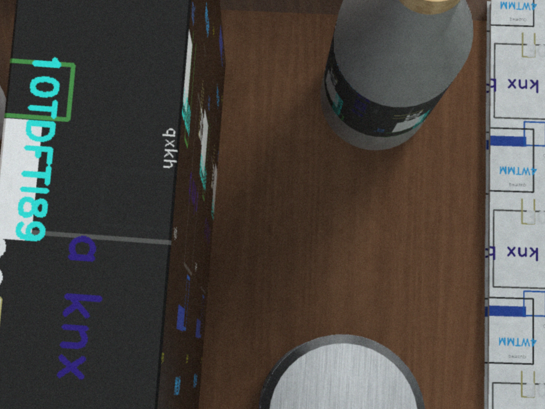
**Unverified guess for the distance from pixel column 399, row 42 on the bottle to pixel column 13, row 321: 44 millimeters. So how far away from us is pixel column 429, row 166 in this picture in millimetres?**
about 676 millimeters

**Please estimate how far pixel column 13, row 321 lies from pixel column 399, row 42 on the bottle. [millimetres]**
about 212 millimeters

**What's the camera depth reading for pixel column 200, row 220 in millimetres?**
about 538 millimeters

